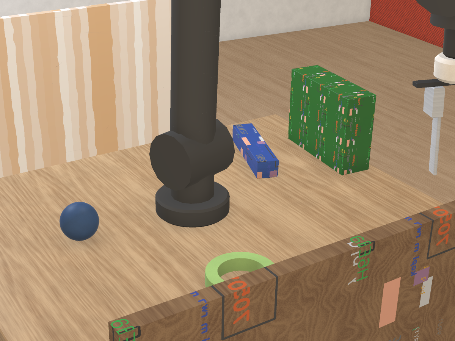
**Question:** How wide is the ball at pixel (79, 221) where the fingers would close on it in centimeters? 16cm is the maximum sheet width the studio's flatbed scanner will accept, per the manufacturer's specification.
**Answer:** 7

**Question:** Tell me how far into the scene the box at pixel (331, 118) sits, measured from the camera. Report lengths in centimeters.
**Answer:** 156

